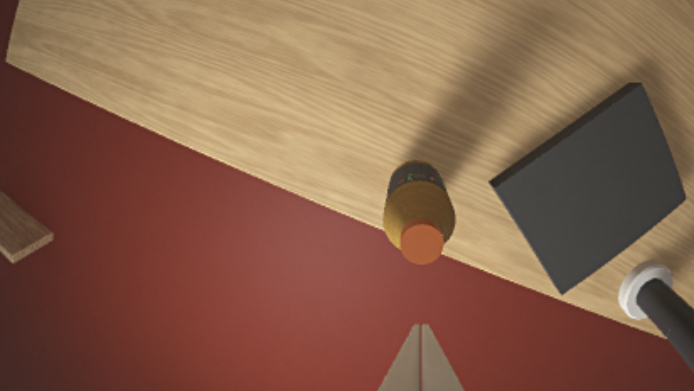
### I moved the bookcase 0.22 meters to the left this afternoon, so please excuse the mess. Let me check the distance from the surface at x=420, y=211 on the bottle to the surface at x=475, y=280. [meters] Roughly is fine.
1.03

